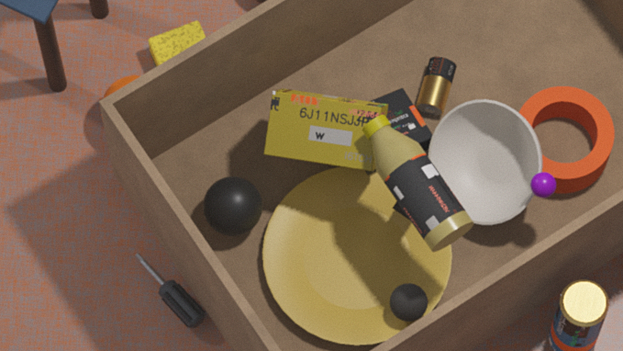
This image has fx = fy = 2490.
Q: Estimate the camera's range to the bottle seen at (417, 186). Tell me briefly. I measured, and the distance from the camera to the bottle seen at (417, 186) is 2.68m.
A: Using the given value, 2.68m.
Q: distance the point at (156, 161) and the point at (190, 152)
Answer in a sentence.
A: It comes to 0.04m.
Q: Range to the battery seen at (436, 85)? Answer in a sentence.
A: The camera is 2.87m from the battery seen at (436, 85).
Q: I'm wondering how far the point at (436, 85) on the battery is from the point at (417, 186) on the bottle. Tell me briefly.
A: 0.23m
